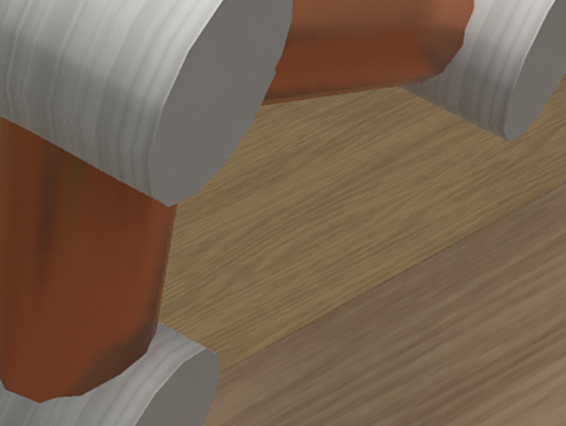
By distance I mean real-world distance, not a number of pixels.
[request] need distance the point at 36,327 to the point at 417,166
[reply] ~1.349 m
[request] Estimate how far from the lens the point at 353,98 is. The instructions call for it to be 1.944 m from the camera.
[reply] Close to 1.991 m.
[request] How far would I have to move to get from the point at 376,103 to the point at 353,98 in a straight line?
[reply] My estimate is 0.023 m.
